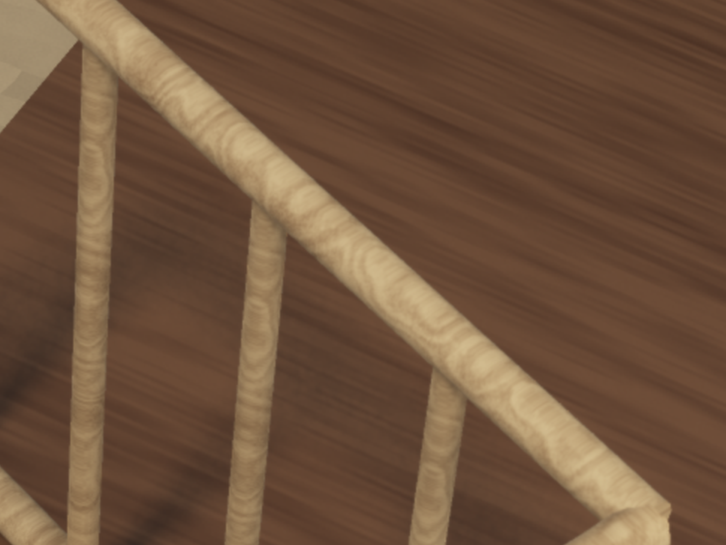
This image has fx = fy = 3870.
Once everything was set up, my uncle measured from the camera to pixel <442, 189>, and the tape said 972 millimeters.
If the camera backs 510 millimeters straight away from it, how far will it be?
1482 millimeters
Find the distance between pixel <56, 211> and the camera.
957 millimeters
